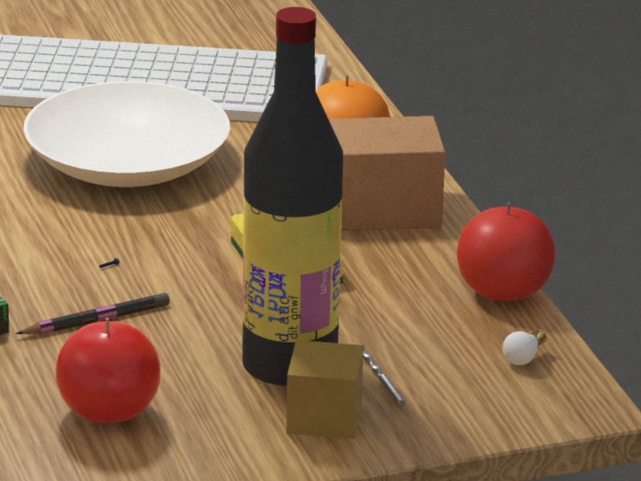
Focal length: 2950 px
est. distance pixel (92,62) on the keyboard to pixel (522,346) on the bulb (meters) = 0.65
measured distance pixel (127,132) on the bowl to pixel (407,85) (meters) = 1.83
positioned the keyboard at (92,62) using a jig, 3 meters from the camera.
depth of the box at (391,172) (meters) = 2.71
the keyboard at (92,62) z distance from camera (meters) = 3
